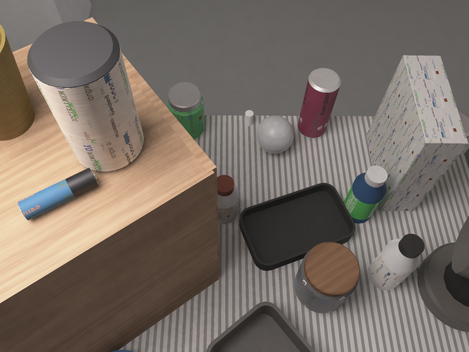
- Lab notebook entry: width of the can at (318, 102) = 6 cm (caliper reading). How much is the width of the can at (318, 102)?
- 6 cm
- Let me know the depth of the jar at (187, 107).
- 88 cm
